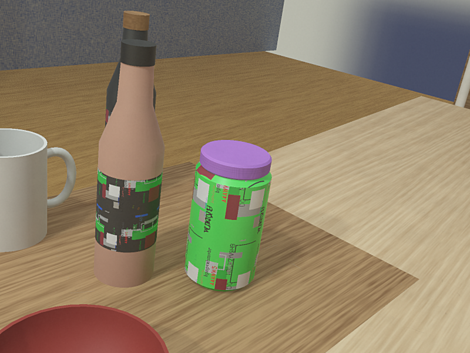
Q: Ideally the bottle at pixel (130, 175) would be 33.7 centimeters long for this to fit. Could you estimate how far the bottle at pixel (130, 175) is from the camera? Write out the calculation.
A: Physical size ≈ 23.4 cm
Edges: (124, 287), (137, 39)
Apparent size = √((137 − 124)² + (287 − 39)²) = 248 px
Focal length ≈ 540 px
Distance = focal length × physical size ÷ apparent size = 540 × 23.4 ÷ 248 = 51.0 cm
